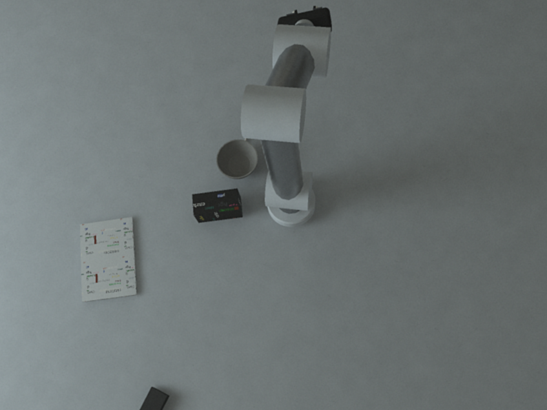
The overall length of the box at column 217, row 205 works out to 0.13m.
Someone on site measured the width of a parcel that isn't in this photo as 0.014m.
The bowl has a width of 0.12m.
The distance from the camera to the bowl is 1.82m.
